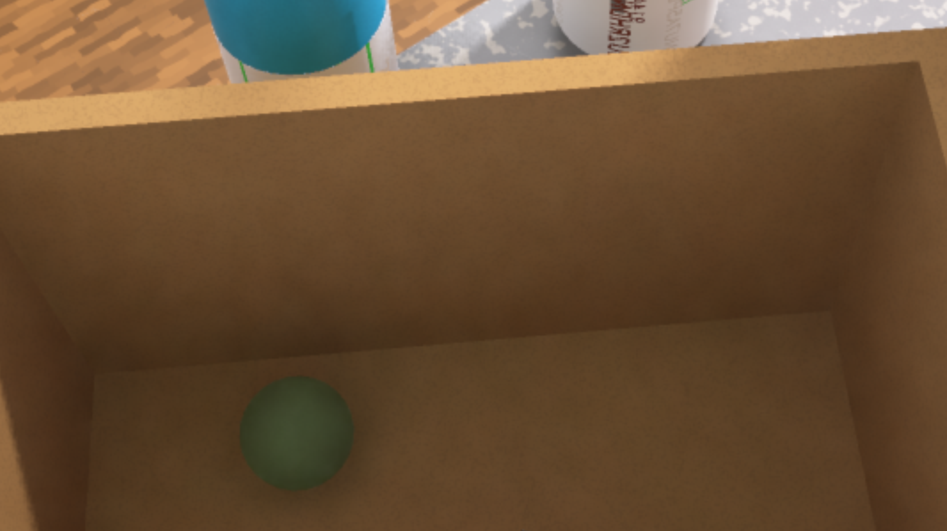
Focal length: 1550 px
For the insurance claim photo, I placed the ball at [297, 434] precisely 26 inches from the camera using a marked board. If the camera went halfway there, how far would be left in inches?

13

